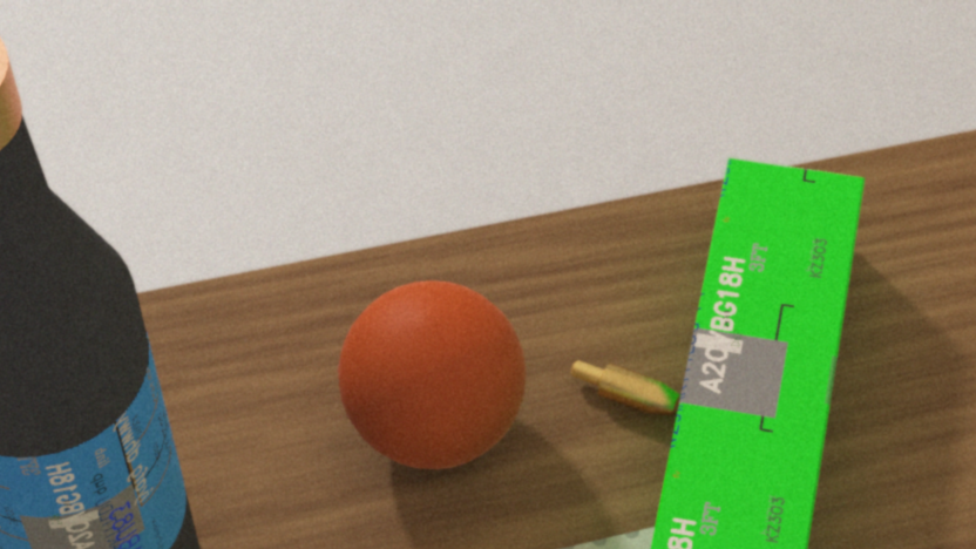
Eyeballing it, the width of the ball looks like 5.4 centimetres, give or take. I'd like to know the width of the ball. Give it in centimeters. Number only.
5.6
